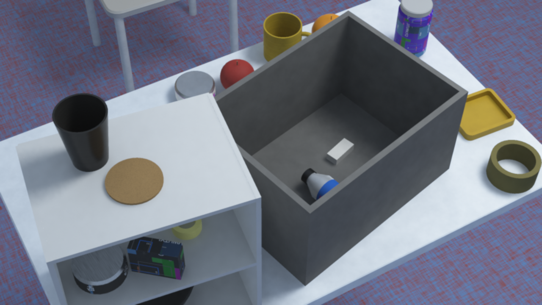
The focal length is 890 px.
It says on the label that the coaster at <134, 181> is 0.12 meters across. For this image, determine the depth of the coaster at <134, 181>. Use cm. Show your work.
Physical span ≈ 12.0 cm (as stated)
Endpoints: (105, 187), (163, 175)
Span in pixels = √((163 − 105)² + (187 − 175)²) = 59 px
Distance = focal length × physical span / span in pixels = 890 × 12.0 / 59 = 181.0 cm
